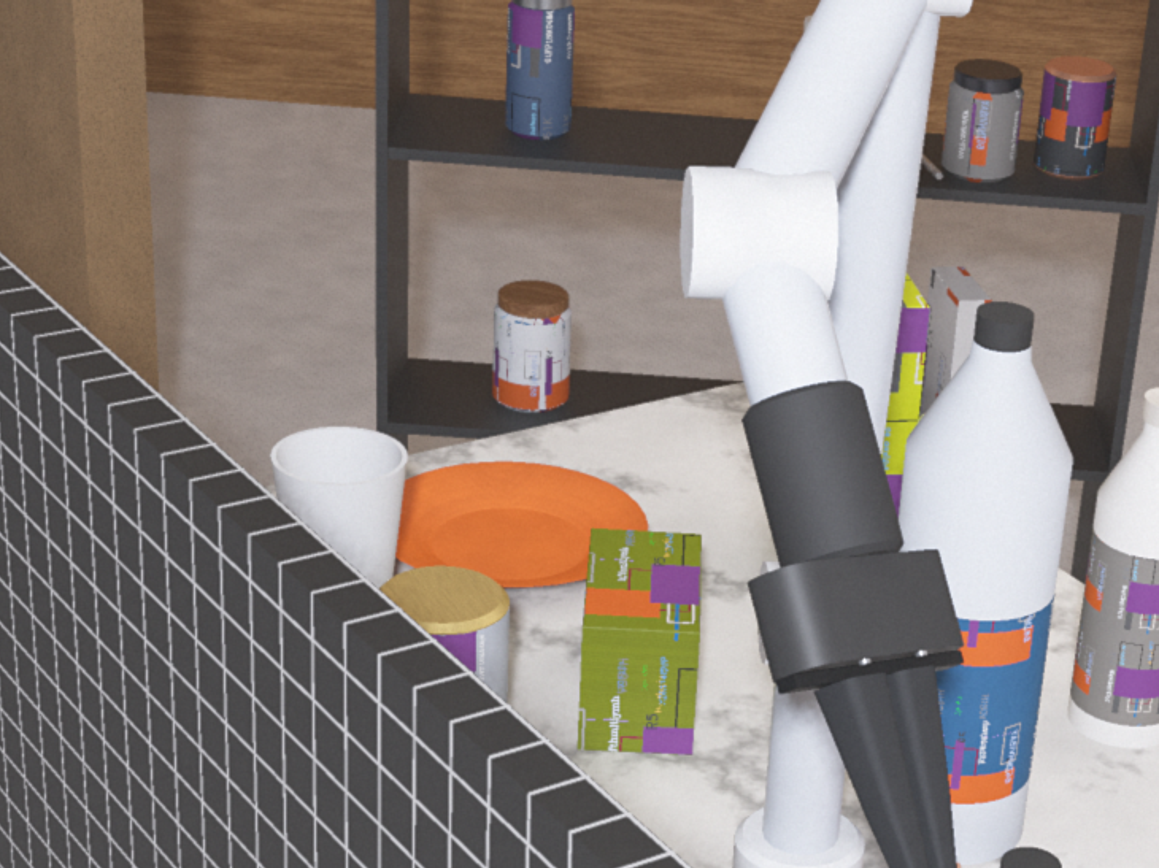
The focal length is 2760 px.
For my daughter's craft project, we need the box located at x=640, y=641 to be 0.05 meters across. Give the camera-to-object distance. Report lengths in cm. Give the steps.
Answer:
Physical span ≈ 6.6 cm
Endpoints: (581, 638), (698, 644)
Apparent span = √((698 - 581)² + (644 - 638)²) = 117 px
Distance = focal length × physical span / apparent span = 2760 × 6.6 / 117 = 155.7 cm
